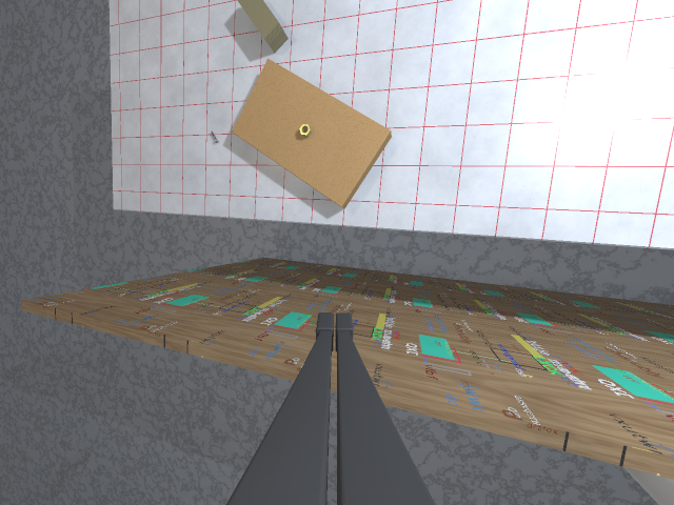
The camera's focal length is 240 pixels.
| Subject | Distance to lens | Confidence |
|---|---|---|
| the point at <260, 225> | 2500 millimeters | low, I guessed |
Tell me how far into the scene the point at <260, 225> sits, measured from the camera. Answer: ~1189 millimeters.
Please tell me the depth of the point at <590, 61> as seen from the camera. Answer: ~302 millimeters.
